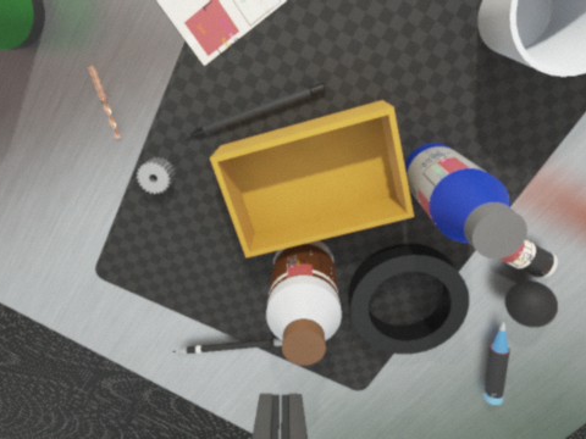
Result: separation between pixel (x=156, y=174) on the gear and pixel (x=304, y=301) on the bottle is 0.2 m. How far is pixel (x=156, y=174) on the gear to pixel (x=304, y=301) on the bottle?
0.2 m

